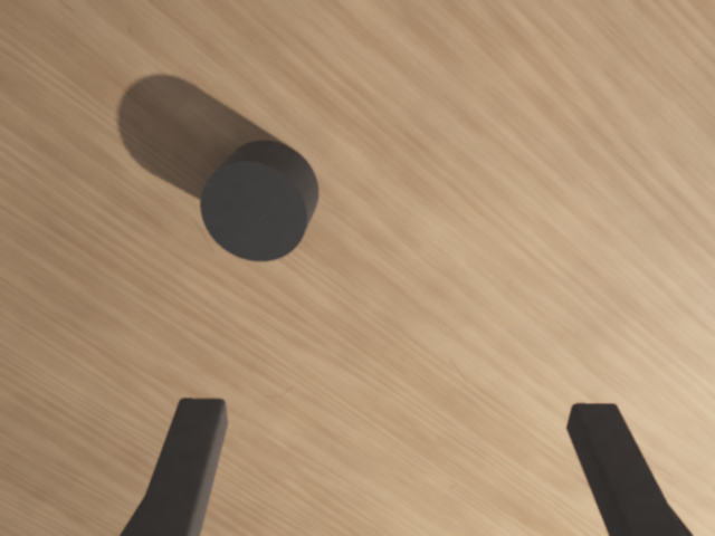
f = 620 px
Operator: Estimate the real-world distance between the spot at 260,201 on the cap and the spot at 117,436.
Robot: Approx. 6.7 inches
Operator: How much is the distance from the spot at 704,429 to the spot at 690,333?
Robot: Approx. 2 inches
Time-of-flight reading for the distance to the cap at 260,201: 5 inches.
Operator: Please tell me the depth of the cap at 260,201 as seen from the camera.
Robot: 5 inches
